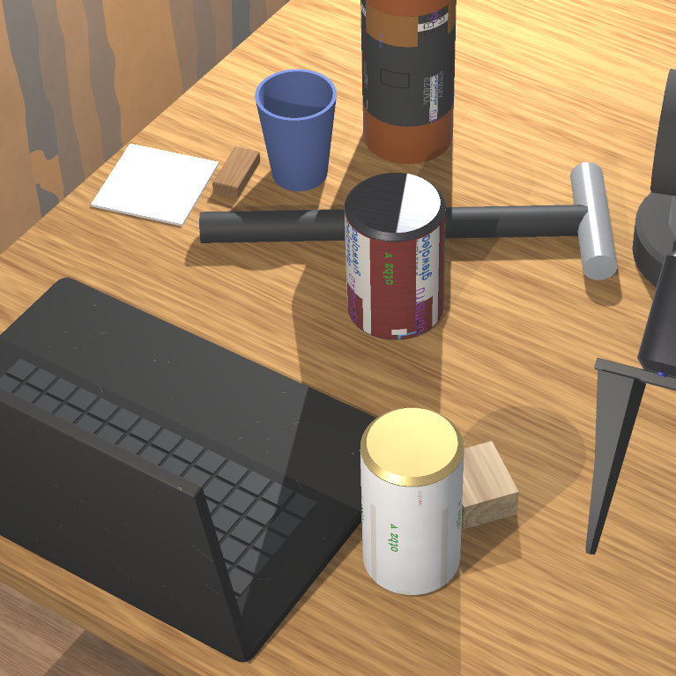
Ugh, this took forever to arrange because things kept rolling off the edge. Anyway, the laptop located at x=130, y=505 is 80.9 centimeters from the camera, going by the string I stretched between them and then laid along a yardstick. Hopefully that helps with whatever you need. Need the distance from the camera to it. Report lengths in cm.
80.9 centimeters

